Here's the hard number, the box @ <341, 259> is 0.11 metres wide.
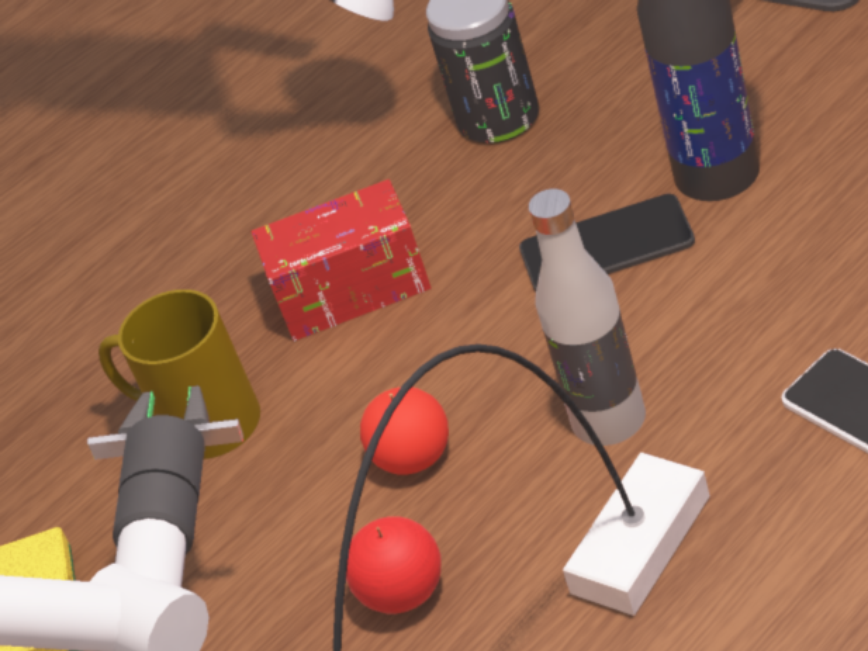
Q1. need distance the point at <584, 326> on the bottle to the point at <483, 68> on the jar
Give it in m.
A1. 0.35

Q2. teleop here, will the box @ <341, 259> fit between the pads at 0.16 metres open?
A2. Yep

